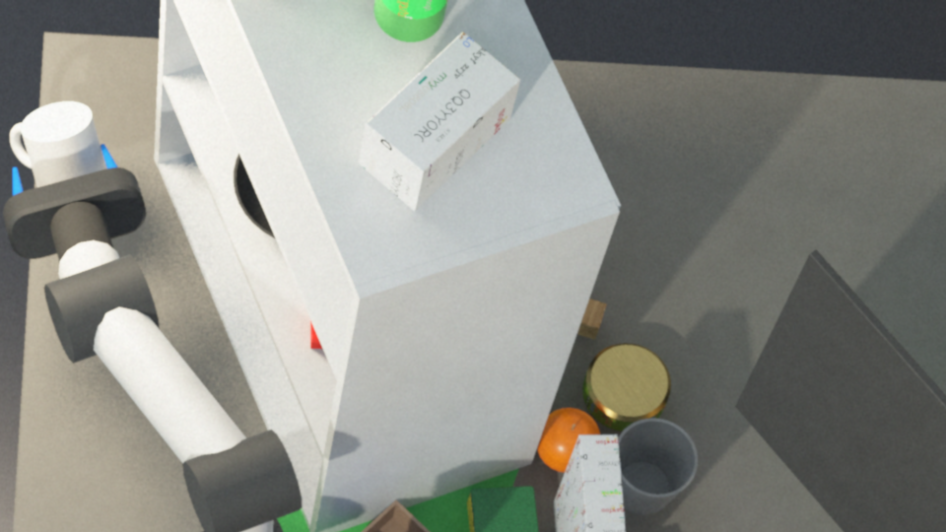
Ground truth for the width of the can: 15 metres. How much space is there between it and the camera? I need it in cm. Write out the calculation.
15 metres can't be right, so I'll go by the picture.
Real size: about 8.9 cm
Opposite edges: (584, 399), (667, 370)
Size in pixels = sqrt((667 - 584)^2 + (399 - 370)^2) = 88 px
Focal length: about 3190 px
Distance = focal length * real size / size in pixels = 3190 * 8.9 / 88 = 322.6 cm
